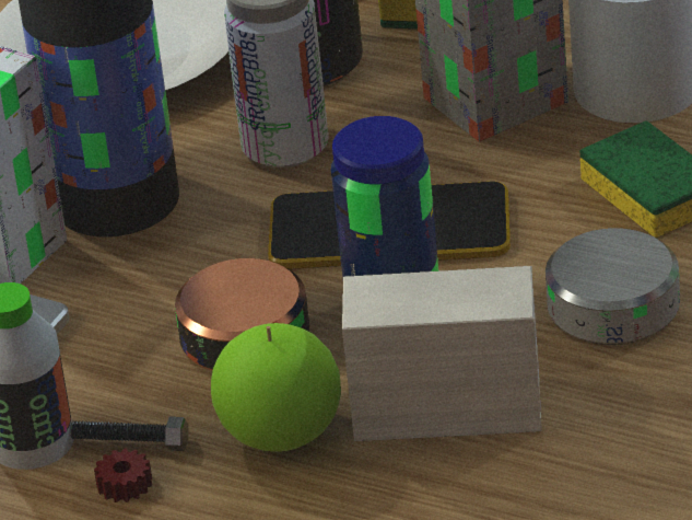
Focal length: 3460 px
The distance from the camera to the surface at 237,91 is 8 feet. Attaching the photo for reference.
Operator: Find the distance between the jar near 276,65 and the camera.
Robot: It's 7.9 feet away.
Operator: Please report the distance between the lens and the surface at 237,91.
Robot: Based on your figure, 8 feet.
